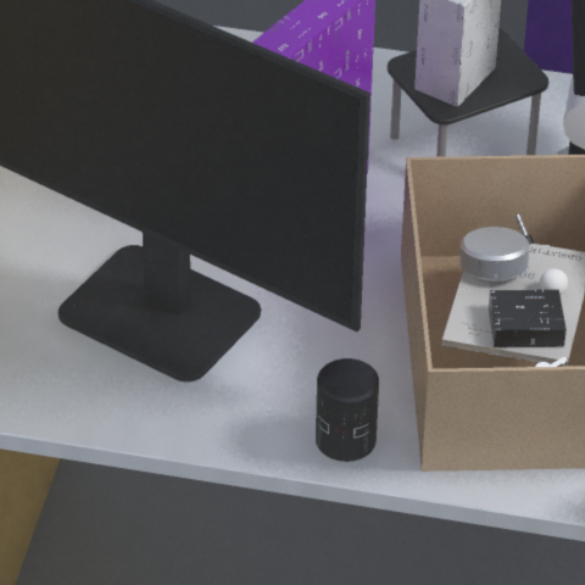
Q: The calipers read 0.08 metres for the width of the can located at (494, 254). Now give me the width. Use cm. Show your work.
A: Real span = 8.0 cm, as given
No estimate is needed, so the answer is 8.0 cm.
